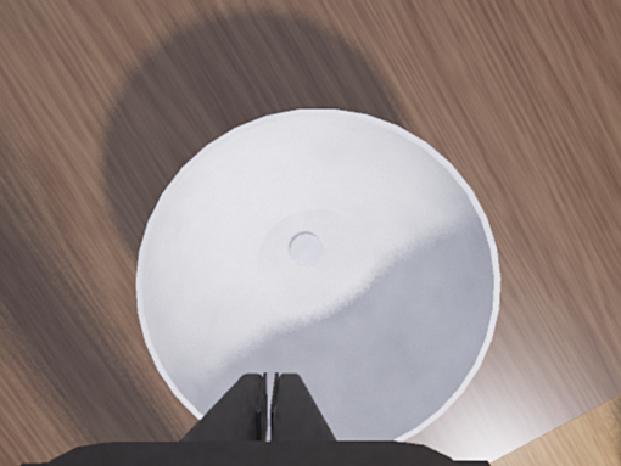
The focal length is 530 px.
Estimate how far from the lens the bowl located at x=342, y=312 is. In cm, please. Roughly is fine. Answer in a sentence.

I'd say 36 cm.

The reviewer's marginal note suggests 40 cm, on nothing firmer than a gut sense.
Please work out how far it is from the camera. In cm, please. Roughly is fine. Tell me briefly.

Estimated at 36 cm.

